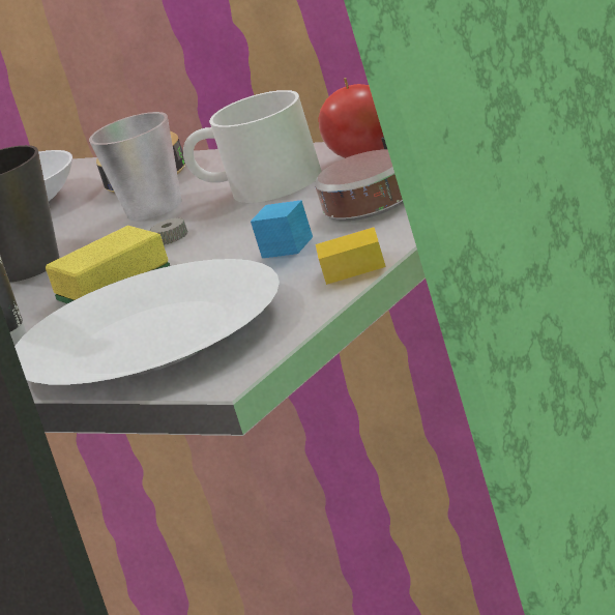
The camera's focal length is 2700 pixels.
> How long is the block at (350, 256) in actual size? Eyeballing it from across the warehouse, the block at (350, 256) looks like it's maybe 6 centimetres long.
Approximately 5 centimetres
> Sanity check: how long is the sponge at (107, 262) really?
Approximately 10 centimetres
